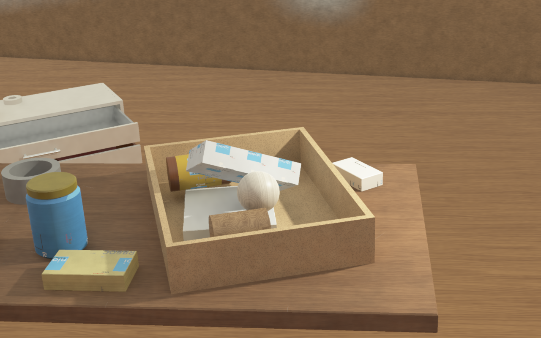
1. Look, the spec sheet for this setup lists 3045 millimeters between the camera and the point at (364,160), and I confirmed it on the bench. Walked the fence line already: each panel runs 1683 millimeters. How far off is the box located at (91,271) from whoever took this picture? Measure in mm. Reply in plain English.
The camera is 951 millimeters from the box located at (91,271).
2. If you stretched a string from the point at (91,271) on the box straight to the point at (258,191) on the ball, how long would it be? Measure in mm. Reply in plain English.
It comes to 230 millimeters.
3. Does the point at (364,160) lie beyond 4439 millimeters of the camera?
no
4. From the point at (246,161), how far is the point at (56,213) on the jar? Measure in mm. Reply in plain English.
It comes to 254 millimeters.
